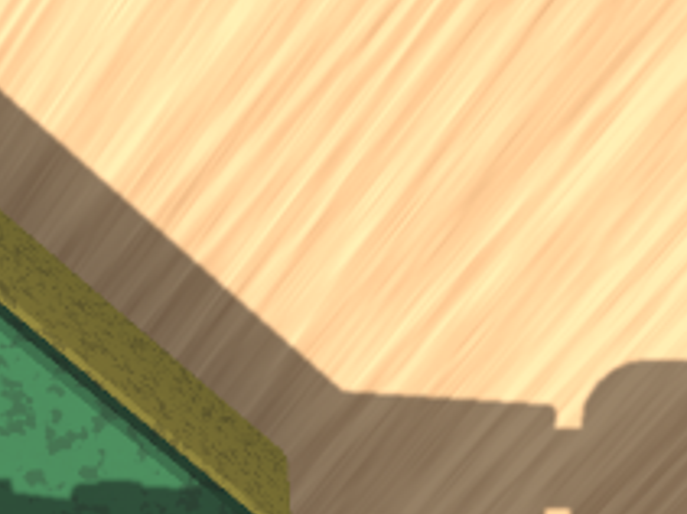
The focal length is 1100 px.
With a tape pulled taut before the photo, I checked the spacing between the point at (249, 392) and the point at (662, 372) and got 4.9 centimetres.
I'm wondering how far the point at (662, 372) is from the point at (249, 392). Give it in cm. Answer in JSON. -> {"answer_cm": 4.9}
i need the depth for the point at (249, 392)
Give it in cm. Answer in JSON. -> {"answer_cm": 12.9}
